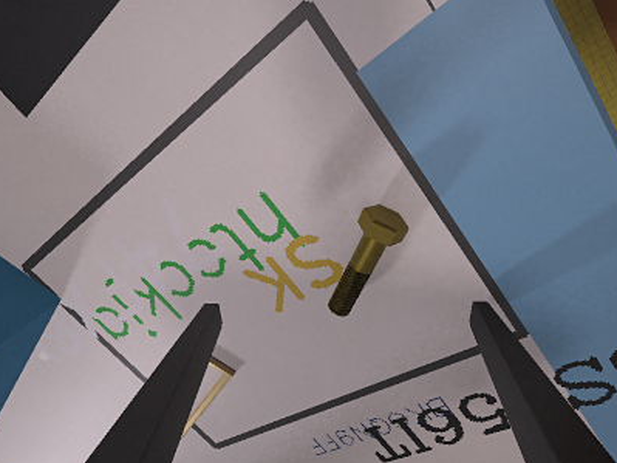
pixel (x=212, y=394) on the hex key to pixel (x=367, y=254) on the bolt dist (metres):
0.103
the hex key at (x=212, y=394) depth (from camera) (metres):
0.175
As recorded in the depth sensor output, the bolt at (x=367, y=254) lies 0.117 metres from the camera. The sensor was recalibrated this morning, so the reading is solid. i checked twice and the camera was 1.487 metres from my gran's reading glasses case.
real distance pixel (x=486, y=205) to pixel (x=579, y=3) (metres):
0.669
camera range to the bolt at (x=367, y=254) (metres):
0.117
